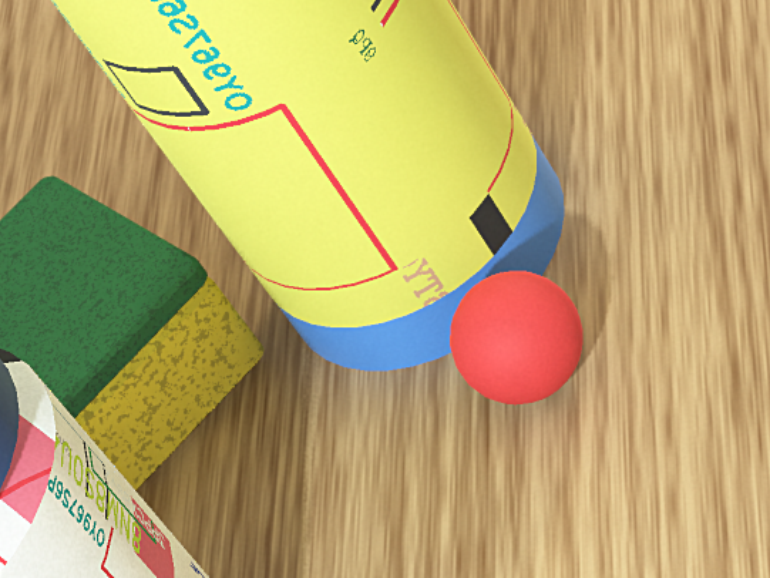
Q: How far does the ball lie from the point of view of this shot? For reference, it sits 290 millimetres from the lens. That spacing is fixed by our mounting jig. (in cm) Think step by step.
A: Distance ≈ 29.0 cm, as given
So the depth is 29.0 cm.
